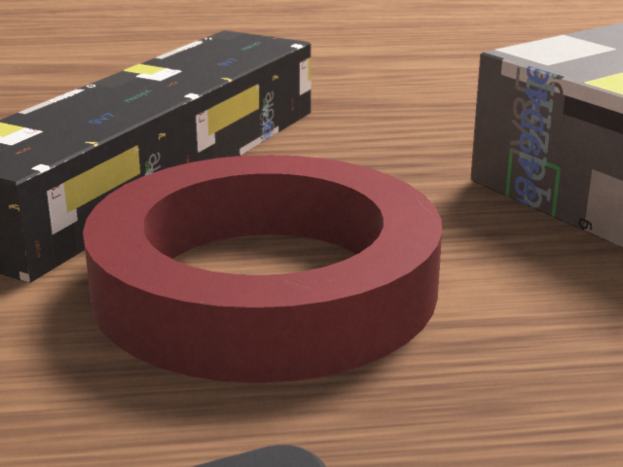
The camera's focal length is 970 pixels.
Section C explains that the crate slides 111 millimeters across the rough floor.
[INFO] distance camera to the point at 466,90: 509 millimeters
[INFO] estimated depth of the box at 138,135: 354 millimeters
